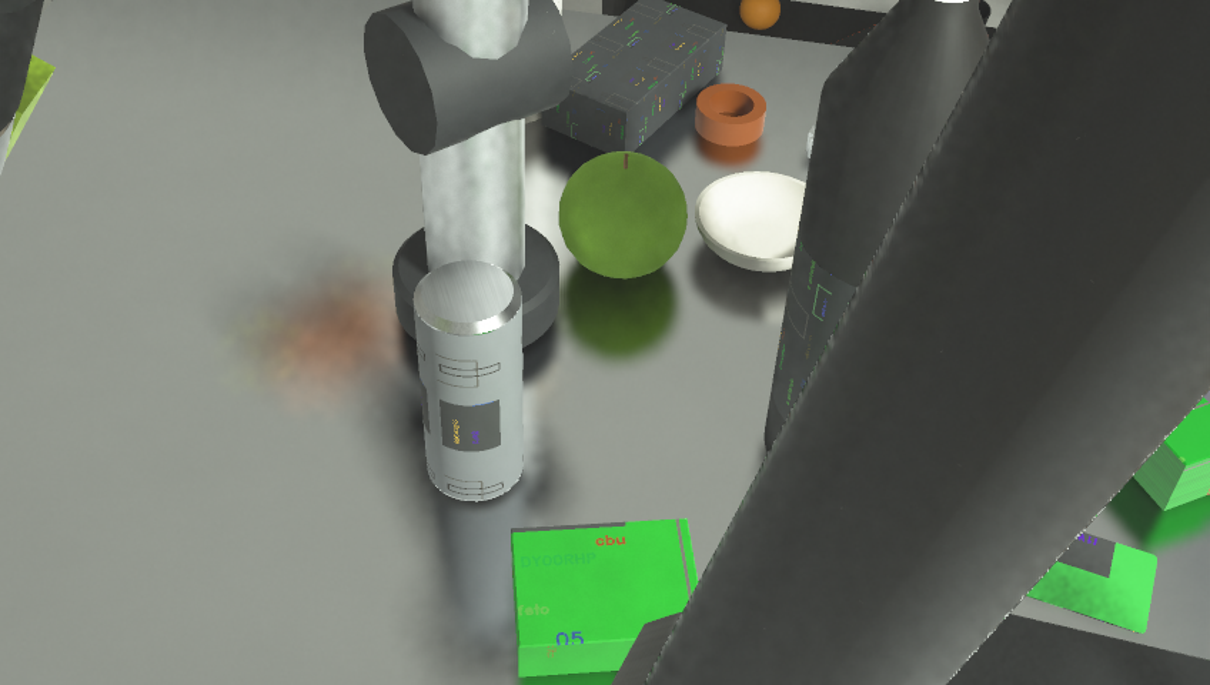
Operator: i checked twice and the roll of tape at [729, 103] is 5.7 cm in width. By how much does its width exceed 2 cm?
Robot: 3.7 cm
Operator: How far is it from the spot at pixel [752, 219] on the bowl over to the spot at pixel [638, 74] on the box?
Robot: 16.3 cm
